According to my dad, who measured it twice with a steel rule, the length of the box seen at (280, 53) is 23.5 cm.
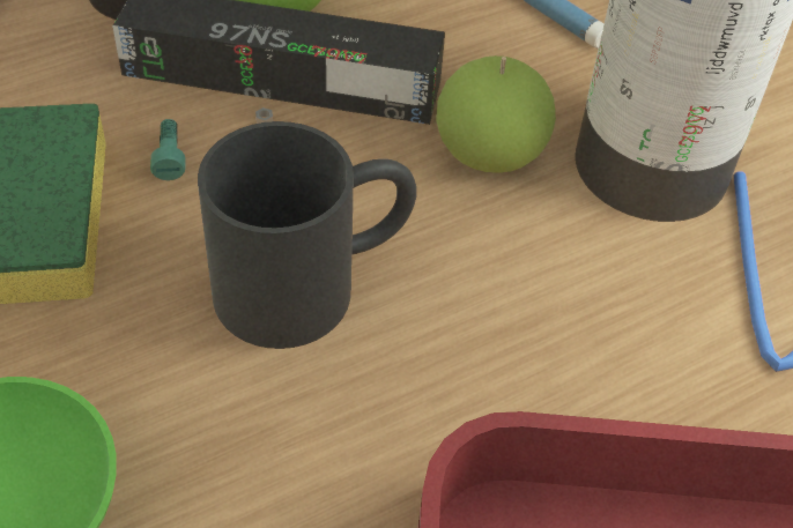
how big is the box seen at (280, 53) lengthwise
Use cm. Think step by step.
Actual size = 23.5 cm, as given
No estimate is needed, so the answer is 23.5 cm.
